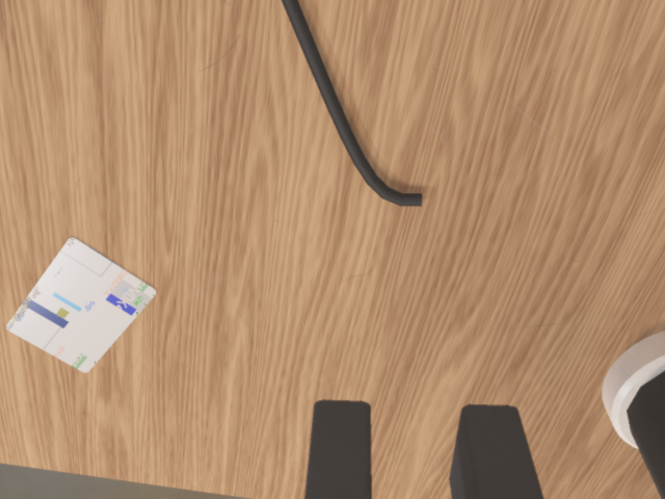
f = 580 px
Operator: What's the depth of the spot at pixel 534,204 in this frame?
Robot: 11.4 in
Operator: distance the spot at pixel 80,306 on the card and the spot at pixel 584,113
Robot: 11.4 in
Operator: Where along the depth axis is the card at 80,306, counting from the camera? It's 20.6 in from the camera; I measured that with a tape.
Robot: 20.6 in
